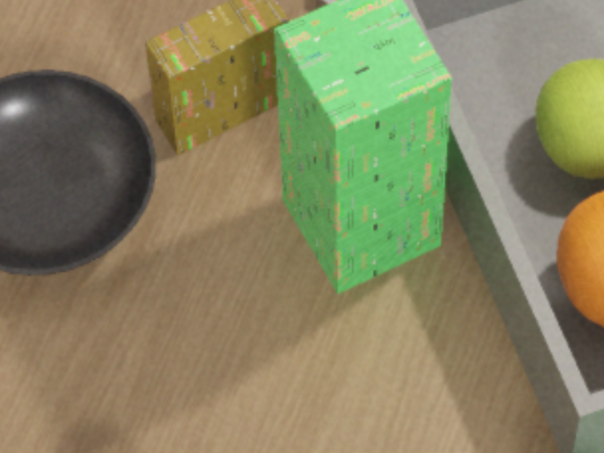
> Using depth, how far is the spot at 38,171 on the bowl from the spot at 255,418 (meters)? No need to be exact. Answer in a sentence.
I'd say 0.2 m.
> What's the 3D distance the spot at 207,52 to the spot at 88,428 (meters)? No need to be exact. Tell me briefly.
0.2 m or so.
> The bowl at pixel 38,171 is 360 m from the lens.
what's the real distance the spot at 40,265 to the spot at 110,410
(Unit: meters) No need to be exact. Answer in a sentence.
The distance is about 0.1 m.
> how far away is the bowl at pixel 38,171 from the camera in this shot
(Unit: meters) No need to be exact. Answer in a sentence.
I think there's been a mix-up: it looks like 1.5 m, not 360 m.
